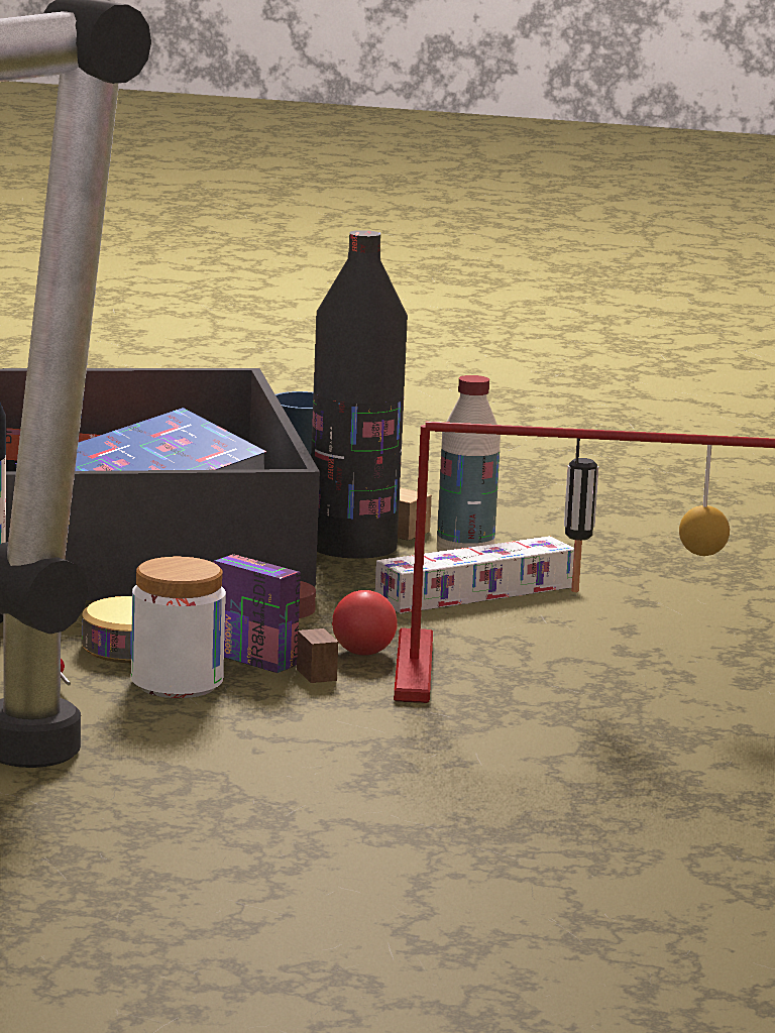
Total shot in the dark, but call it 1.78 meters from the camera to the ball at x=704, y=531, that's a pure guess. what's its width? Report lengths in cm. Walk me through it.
Distance ≈ 237.6 cm
Opposite edges: (679, 530), (729, 530)
Size in pixels = 729 - 679 = 50 px
Focal length ≈ 2830 px
Real size = distance × size in pixels / focal length = 237.6 × 50 / 2830 = 4.2 cm
